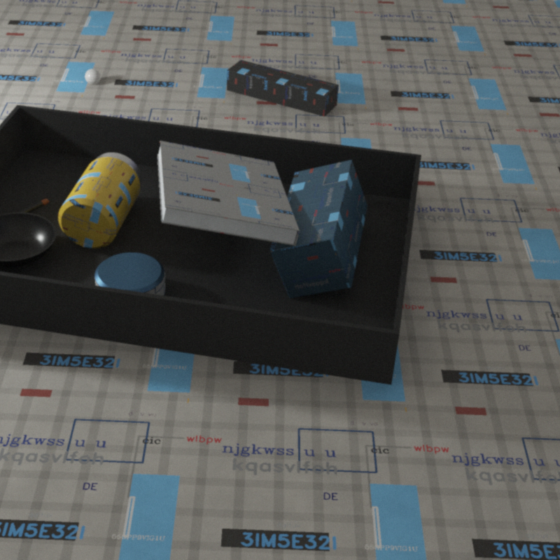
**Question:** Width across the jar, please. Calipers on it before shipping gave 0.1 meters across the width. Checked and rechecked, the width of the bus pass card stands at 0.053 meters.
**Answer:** 0.1 meters

